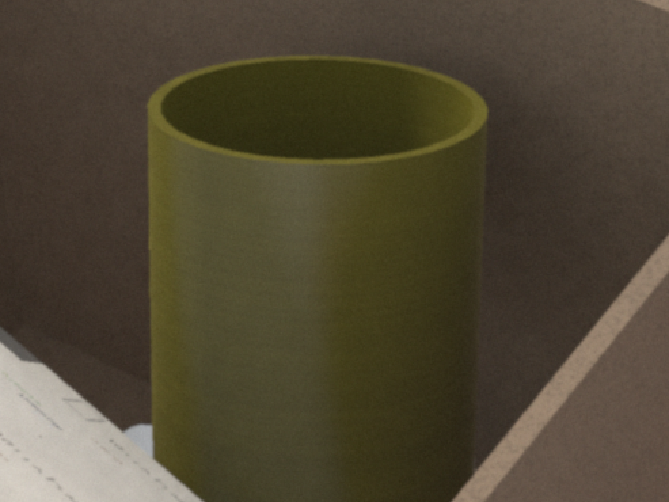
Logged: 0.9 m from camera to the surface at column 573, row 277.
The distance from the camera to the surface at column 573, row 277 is 0.9 m.
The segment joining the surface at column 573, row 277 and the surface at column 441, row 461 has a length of 0.109 m.
